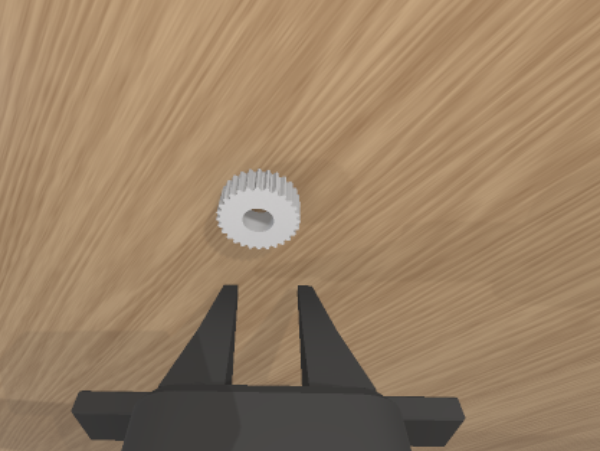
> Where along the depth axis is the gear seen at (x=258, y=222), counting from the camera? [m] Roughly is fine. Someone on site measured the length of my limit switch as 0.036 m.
0.12 m
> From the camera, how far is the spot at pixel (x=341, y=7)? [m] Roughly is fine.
0.08 m
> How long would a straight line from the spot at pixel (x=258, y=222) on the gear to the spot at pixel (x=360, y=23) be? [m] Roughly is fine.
0.07 m
